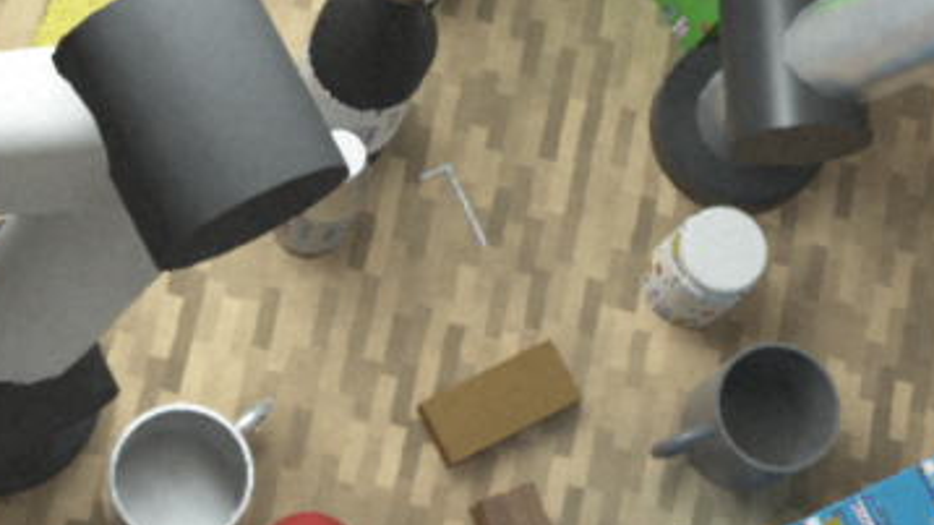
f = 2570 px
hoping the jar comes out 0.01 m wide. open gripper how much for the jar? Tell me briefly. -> The true width of the jar is 0.06 m.
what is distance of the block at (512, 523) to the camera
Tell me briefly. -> The distance from the camera to the block at (512, 523) is 1.65 m.
